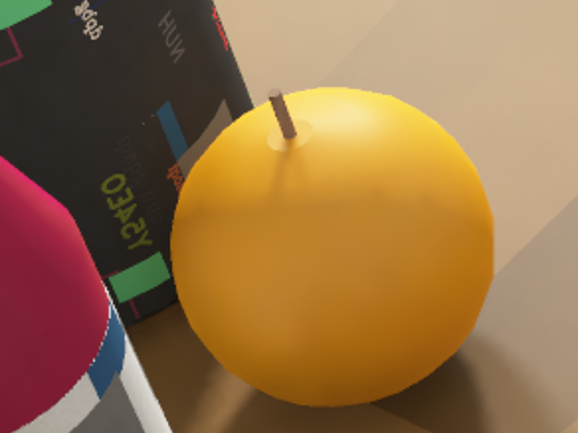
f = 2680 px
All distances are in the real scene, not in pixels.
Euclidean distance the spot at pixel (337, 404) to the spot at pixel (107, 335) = 3.4 inches
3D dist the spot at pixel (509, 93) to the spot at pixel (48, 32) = 4.6 inches
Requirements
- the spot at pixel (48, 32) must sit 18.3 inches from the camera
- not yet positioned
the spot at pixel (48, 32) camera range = 19.6 inches
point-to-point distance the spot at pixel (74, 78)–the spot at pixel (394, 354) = 3.2 inches
